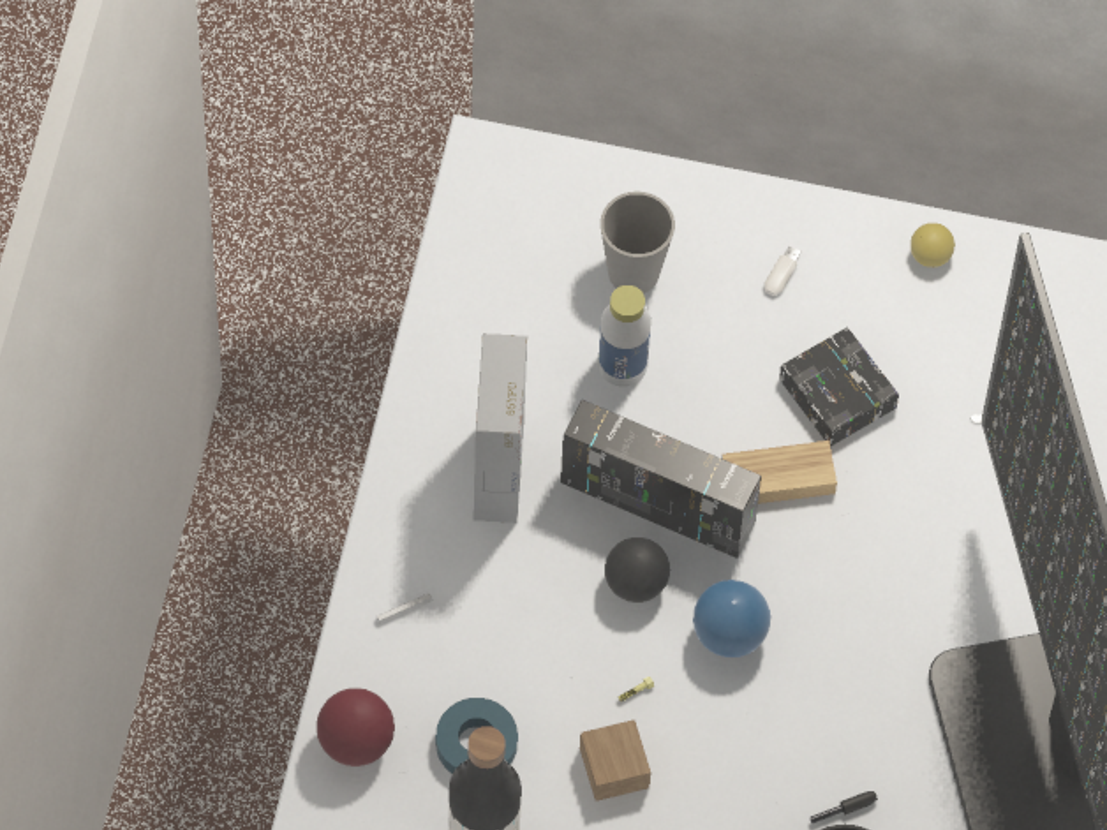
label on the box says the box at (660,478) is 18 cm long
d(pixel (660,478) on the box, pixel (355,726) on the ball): 34 cm.
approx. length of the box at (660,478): 18 cm.
